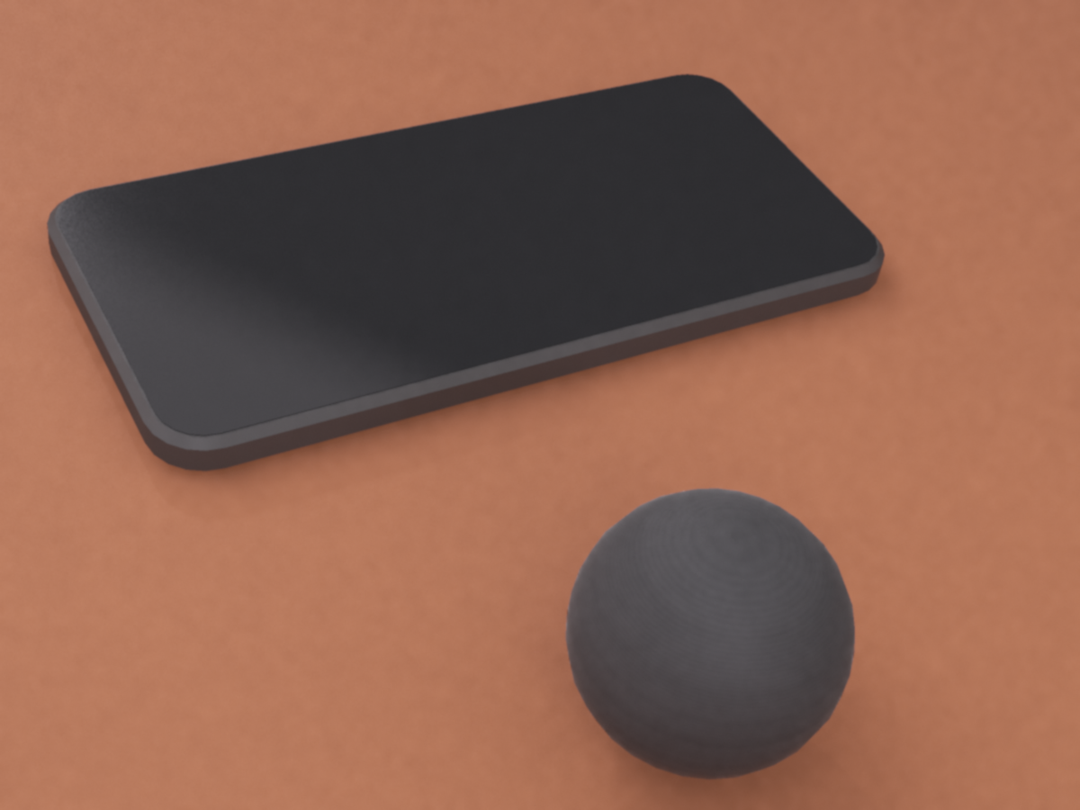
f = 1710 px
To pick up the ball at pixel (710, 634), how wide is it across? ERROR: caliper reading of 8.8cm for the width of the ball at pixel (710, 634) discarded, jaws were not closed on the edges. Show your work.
Depth ~ 24.7 cm
Endpoints: (606, 530), (812, 736)
Size in pixels = sqrt((812 - 606)**2 + (736 - 530)**2) = 291 px
True size = depth * size in pixels / focal length = 24.7 * 291 / 1710 = 4.2 cm
